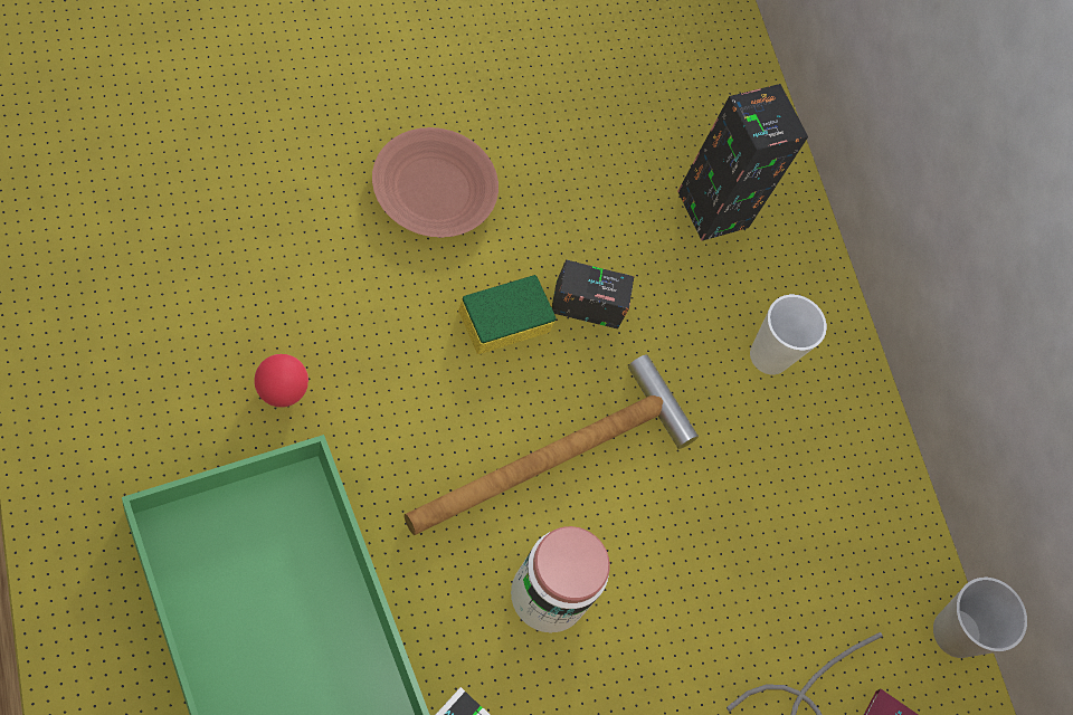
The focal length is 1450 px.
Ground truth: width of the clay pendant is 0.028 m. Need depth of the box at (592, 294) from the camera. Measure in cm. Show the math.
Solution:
True size ≈ 8.6 cm
Edges: (555, 285), (629, 303)
Size in pixels = √((629 − 555)² + (303 − 285)²) = 76 px
Distance from the camera = focal length × true size / size in pixels = 1450 × 8.6 / 76 = 164.1 cm
